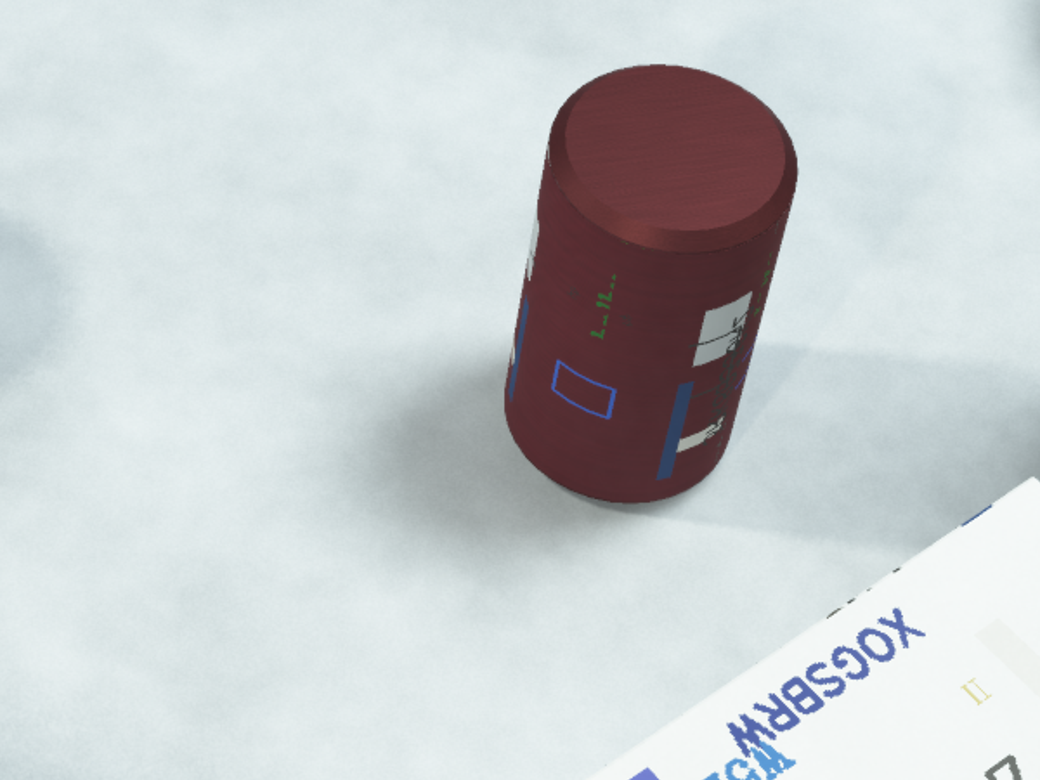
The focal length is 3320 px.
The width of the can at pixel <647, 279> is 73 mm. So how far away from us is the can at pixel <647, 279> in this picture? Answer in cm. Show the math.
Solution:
Actual size = 7.3 cm (given)
Edges: (527, 260), (764, 307)
Apparent size = sqrt((764 - 527)^2 + (307 - 260)^2) = 242 px
Distance = focal length * actual size / apparent size = 3320 * 7.3 / 242 = 100.1 cm
